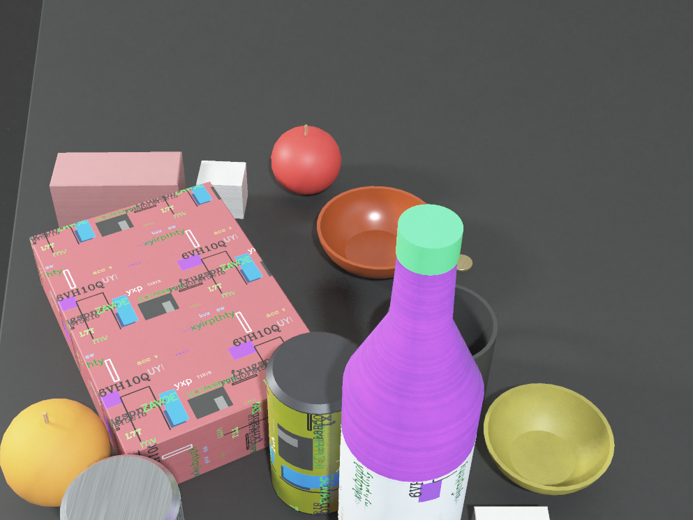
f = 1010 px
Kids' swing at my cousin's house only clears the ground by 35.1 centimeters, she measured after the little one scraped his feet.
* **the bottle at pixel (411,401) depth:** 50.8 centimeters
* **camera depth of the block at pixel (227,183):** 88.4 centimeters
